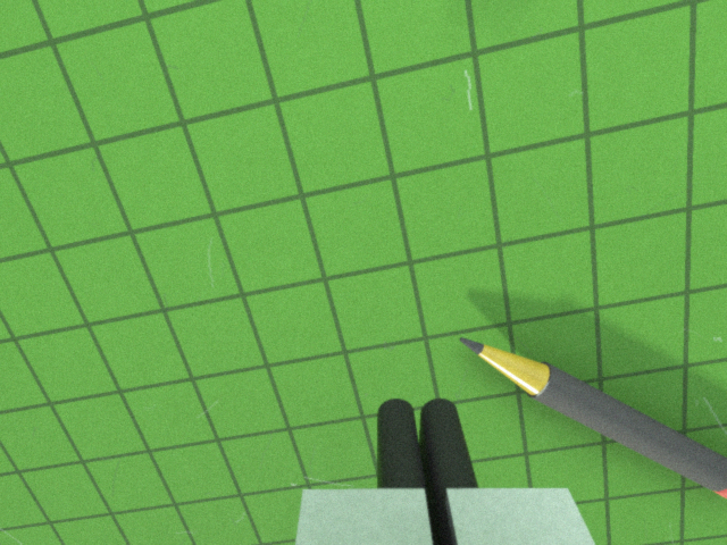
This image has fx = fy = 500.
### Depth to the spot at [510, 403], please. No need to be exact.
The depth is 14 cm.

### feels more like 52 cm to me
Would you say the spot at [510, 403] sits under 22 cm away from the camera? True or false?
true

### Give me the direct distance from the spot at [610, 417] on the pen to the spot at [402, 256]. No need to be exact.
About 7 cm, straight-line.

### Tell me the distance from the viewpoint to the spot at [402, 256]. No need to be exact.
Around 12 cm.

